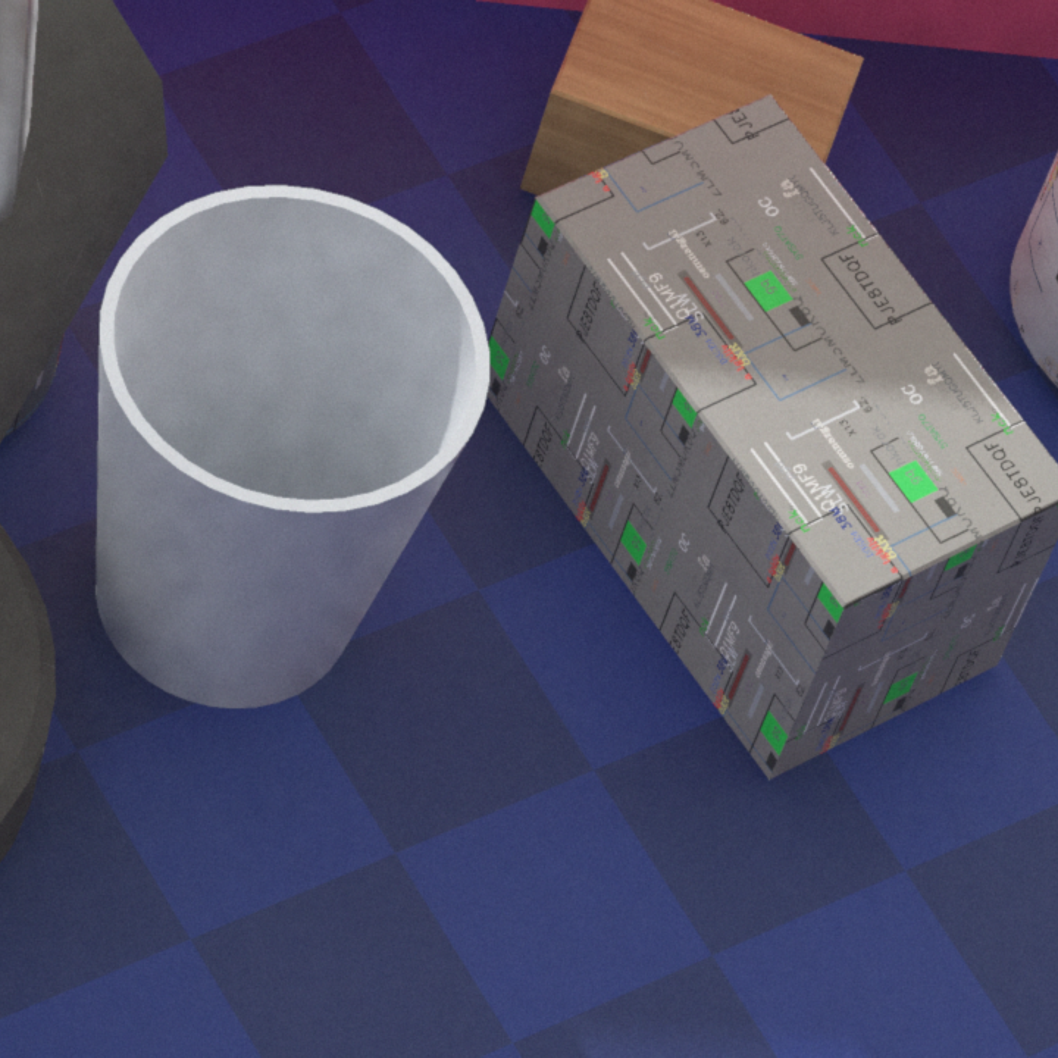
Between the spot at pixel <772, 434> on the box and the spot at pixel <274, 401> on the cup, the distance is 0.12 m.
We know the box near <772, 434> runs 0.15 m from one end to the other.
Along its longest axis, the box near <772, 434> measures 0.15 m.
